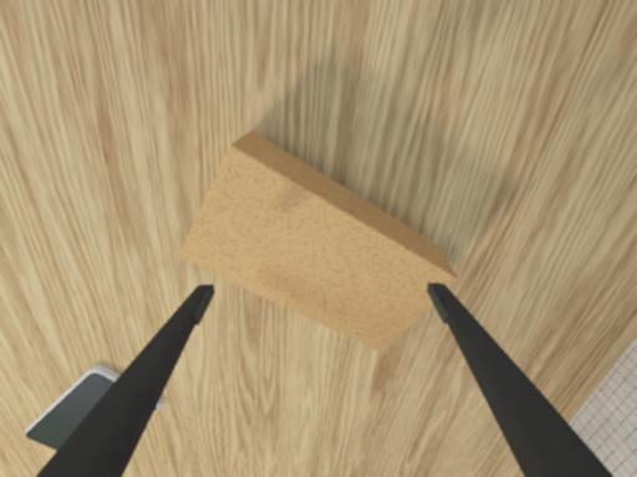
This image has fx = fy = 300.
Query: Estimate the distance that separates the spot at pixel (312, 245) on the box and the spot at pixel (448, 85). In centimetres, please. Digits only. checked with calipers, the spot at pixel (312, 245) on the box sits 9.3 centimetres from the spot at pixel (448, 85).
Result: 9.3
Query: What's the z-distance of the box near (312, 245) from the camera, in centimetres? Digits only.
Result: 12.8
